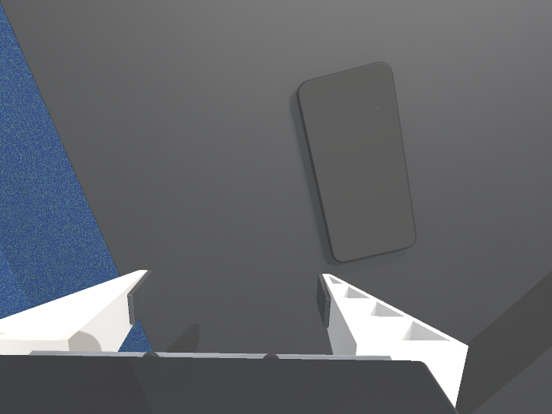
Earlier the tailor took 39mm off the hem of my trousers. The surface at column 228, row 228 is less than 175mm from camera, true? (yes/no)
no

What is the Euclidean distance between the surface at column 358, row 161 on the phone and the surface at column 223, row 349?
212mm

